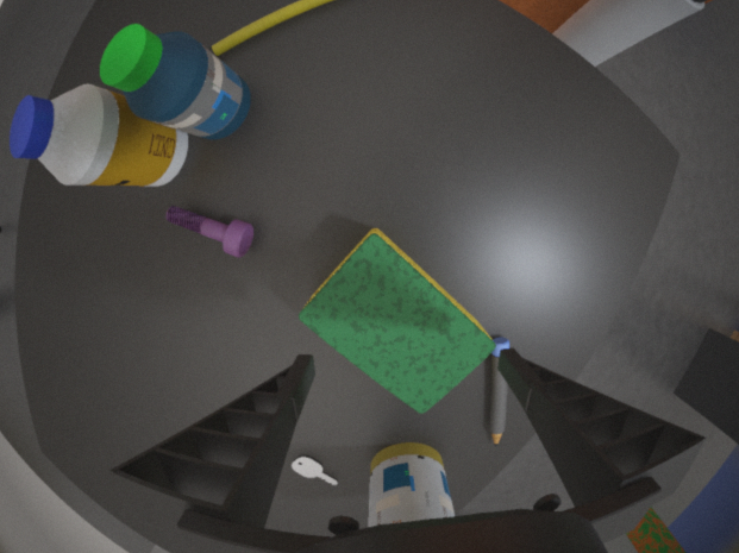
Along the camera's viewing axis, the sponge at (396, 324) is 17.1 cm out.
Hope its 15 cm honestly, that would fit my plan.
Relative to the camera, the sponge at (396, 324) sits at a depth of 17.1 cm.
